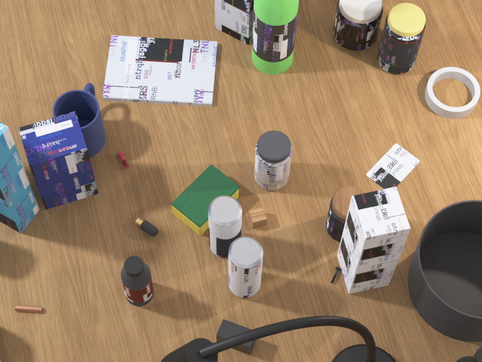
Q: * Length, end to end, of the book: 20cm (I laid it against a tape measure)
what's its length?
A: The stated value is 20cm.
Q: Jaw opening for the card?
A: 5cm
